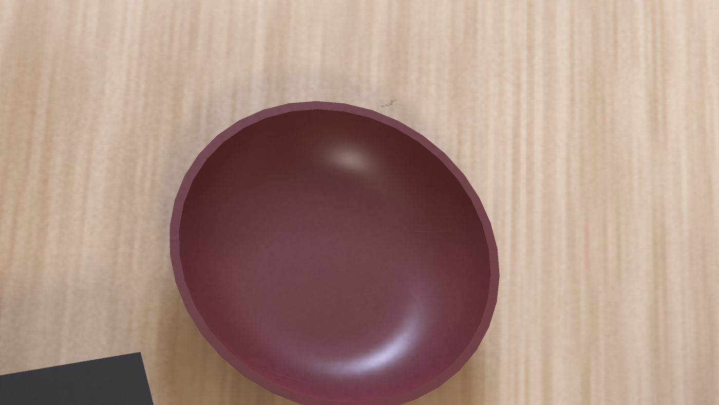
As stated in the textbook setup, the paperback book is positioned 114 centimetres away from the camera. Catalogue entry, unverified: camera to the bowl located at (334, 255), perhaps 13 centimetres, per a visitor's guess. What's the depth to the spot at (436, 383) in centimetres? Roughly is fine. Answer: 68 centimetres
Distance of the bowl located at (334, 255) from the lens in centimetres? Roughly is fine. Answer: 71 centimetres
